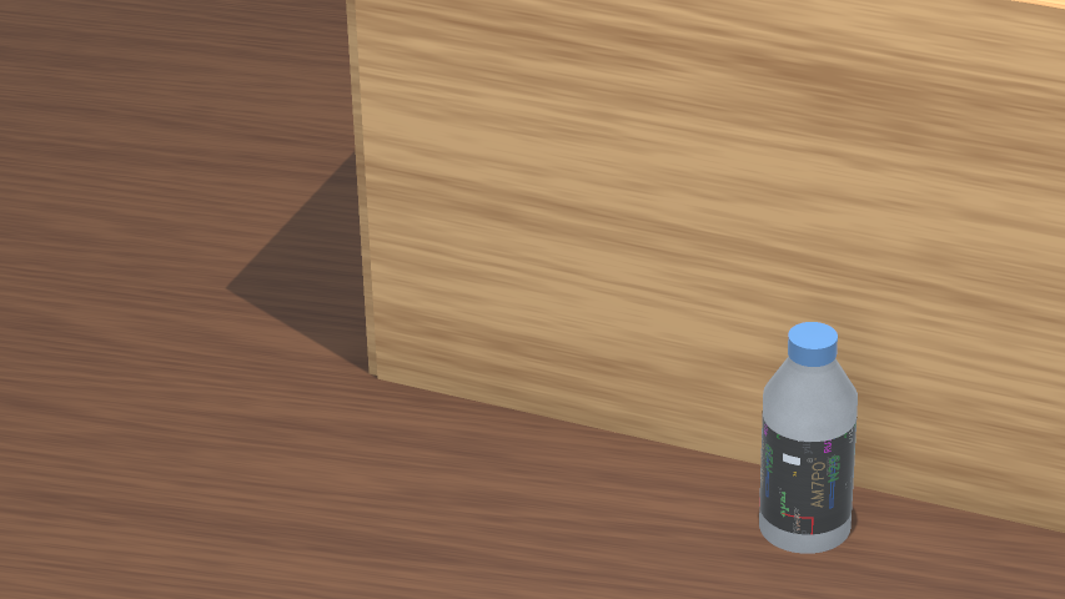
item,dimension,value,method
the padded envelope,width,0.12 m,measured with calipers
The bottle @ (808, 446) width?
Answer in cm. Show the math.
Depth ≈ 165.7 cm
Edges: (762, 435), (854, 440)
Size in the image = √((854 − 762)² + (440 − 435)²) = 92 px
Focal length ≈ 2700 px
Actual size = depth × size in the image ÷ focal length = 165.7 × 92 ÷ 2700 = 5.6 cm
